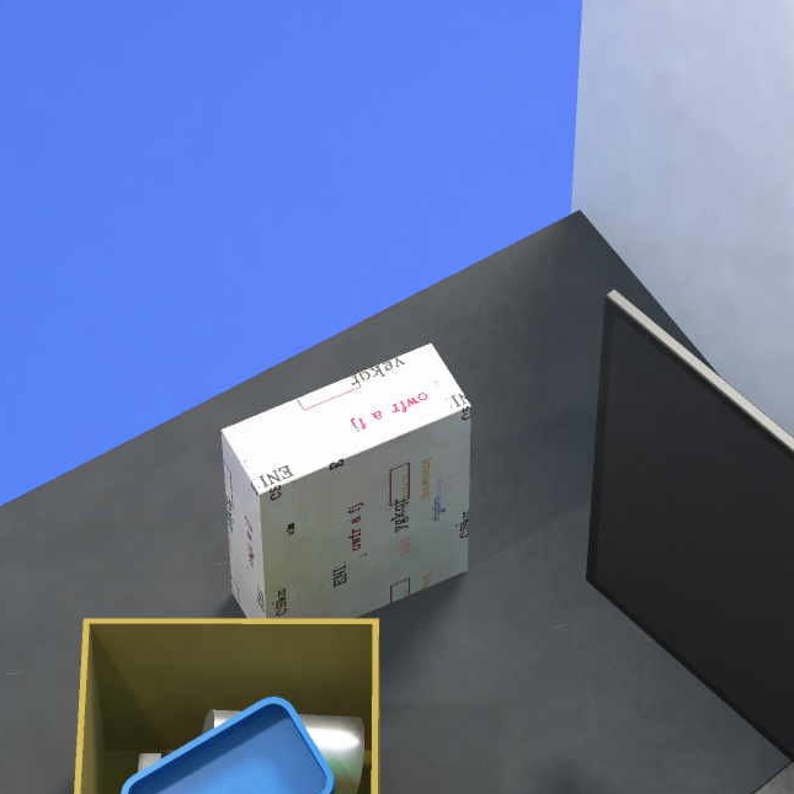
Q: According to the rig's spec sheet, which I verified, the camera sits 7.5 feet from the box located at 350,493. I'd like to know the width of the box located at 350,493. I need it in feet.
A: 0.5 feet
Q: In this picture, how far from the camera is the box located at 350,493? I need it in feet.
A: 7.5 feet, going by the figure you gave.
